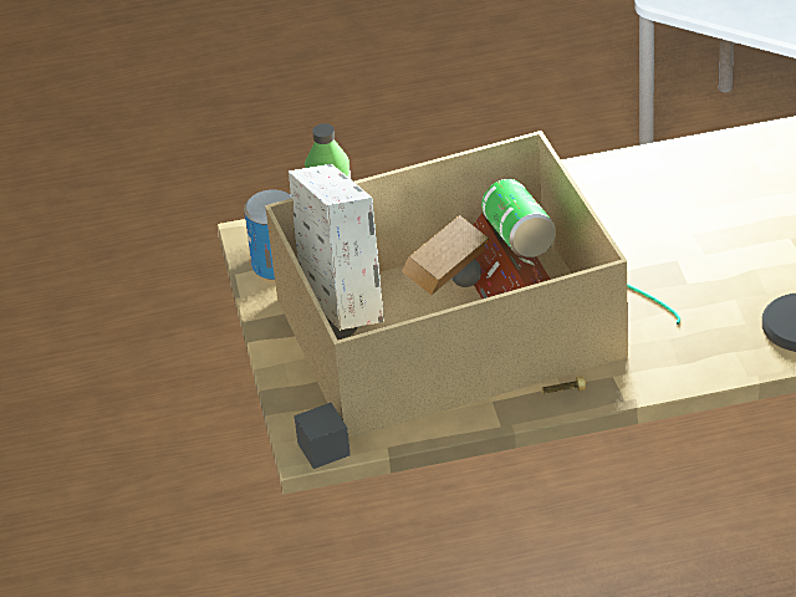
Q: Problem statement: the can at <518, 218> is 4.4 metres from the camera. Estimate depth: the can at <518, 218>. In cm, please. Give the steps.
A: Depth ≈ 440.0 cm (from the question)
So the depth is 440.0 cm.
